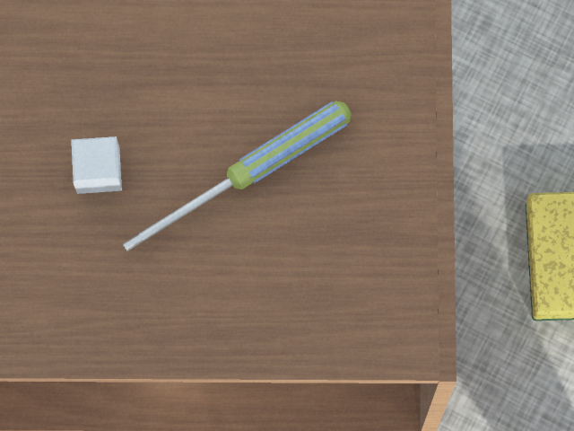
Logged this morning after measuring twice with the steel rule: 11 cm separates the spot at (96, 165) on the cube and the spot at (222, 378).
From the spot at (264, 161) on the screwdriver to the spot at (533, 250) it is 49 cm.
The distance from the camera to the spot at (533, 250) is 143 cm.
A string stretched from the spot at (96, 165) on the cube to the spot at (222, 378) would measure 11 cm.
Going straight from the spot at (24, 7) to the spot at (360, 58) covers 16 cm.
